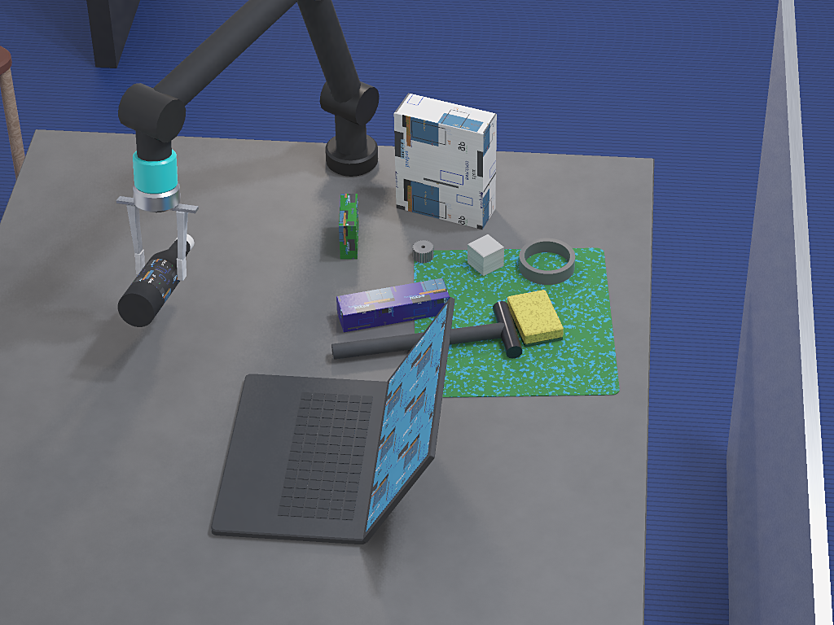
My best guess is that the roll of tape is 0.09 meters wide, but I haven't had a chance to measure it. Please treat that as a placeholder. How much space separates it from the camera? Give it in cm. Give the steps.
Physical span ≈ 9.1 cm
Endpoints: (519, 261), (574, 261)
Span in the image = 574 - 519 = 55 px
Focal length ≈ 2180 px
Depth = focal length × physical span / span in the image = 2180 × 9.1 / 55 = 360.7 cm
